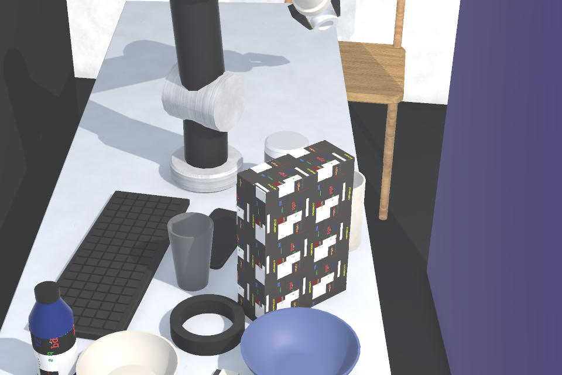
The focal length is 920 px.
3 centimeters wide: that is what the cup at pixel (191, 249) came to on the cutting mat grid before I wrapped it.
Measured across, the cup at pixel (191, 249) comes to 3 centimeters.
